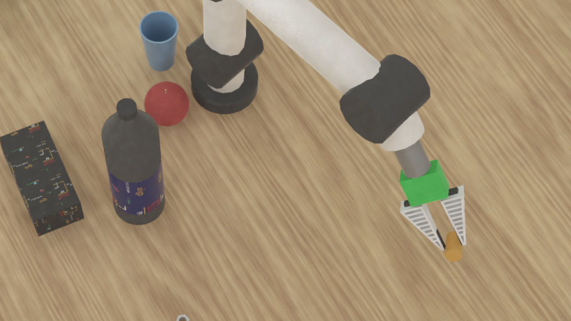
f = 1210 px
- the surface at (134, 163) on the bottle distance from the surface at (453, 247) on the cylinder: 1.7ft.
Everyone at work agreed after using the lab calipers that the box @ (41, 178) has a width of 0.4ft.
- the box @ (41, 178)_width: 0.4ft.
